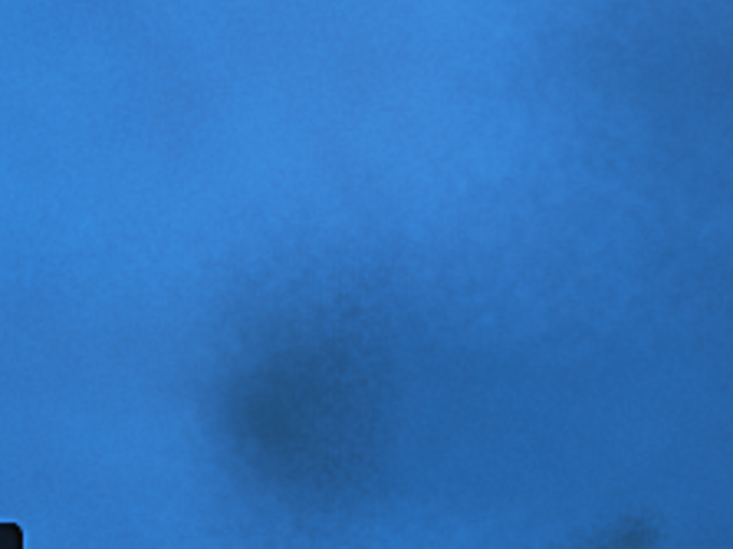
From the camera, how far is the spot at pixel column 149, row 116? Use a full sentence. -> The distance between the lens and the spot at pixel column 149, row 116 is 176 mm.
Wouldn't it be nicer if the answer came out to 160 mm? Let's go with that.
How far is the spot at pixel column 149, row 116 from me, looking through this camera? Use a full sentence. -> The camera sees the spot at pixel column 149, row 116 at a depth of 176 mm.
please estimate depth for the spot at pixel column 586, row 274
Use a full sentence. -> The camera is separated from the spot at pixel column 586, row 274 by 166 mm.
